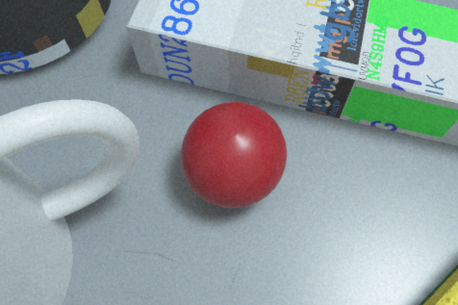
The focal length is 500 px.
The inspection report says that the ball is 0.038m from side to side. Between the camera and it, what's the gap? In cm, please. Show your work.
Physical span ≈ 3.8 cm, as given
Opposite edges: (183, 138), (283, 171)
Span in pixels = √((283 − 183)² + (171 − 138)²) = 105 px
Distance from the camera = focal length × physical span / span in pixels = 500 × 3.8 / 105 = 18.1 cm
